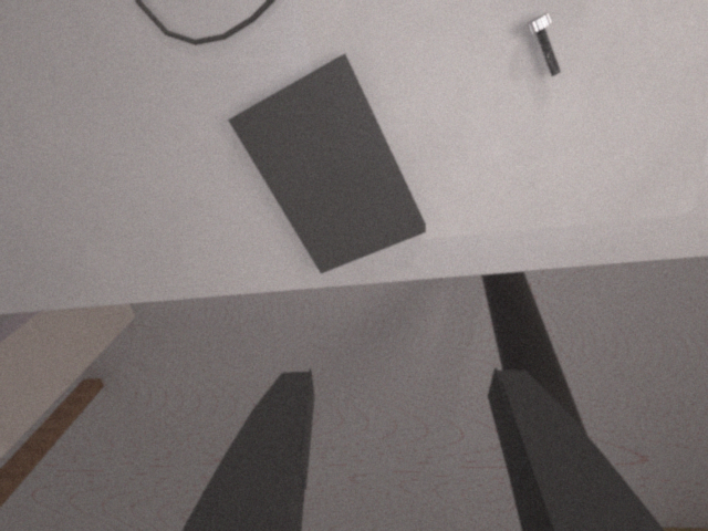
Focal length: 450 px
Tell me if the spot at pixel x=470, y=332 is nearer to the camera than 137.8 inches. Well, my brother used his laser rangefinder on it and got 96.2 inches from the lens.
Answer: yes
